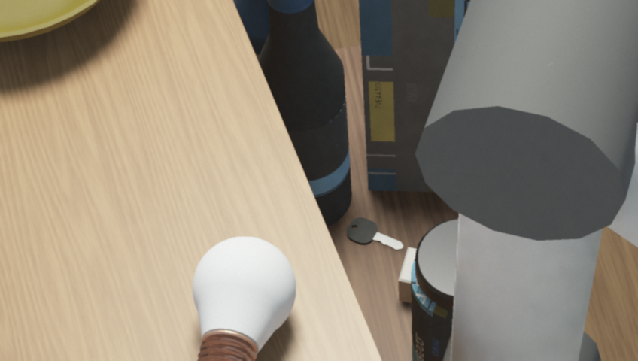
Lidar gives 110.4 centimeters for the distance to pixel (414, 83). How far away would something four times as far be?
441.6 centimeters
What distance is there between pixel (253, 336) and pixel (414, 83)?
40.1 centimeters
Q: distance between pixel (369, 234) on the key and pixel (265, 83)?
33.7 centimeters
